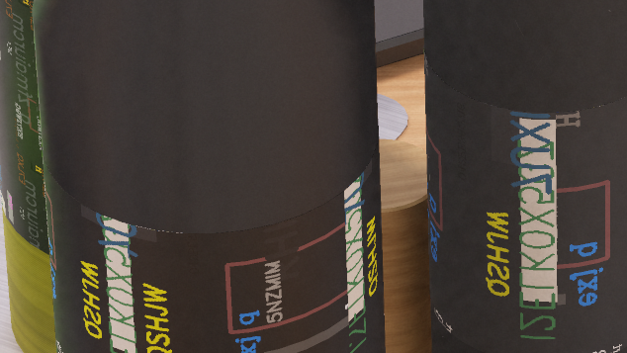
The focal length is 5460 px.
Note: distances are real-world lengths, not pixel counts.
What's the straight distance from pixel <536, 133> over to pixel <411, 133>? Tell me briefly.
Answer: Just about 7.6 inches.
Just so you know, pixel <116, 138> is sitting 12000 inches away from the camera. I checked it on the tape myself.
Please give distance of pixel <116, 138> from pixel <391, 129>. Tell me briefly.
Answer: Estimated: 12.1 inches.
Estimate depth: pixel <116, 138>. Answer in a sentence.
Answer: It looks closer to 47 inches, so I'd double-check that 12000 inches.
